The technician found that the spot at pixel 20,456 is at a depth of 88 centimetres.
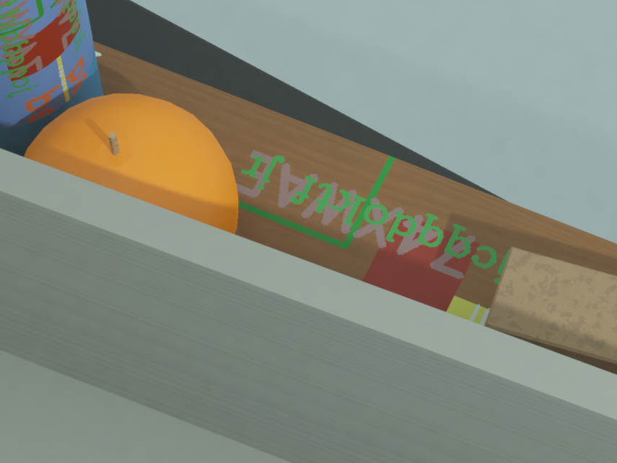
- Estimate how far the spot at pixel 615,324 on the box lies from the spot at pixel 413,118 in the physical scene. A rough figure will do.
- 125 centimetres
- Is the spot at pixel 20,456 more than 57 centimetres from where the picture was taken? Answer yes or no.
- yes
